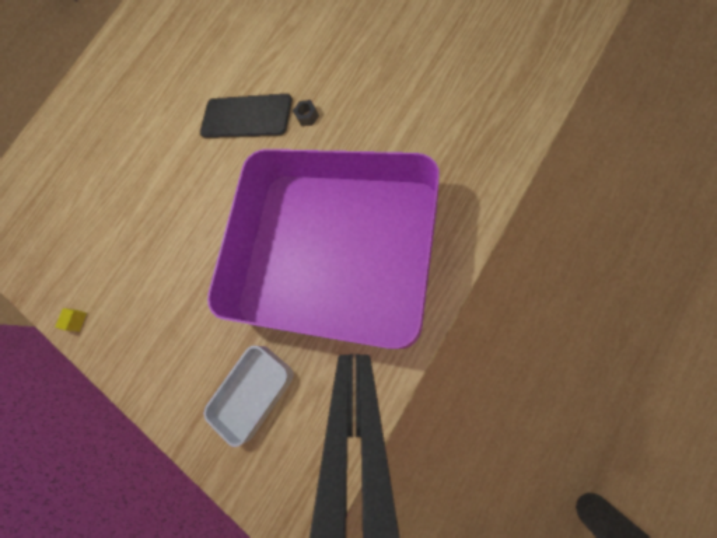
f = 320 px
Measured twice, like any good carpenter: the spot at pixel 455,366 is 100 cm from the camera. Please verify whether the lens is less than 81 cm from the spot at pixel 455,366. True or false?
false
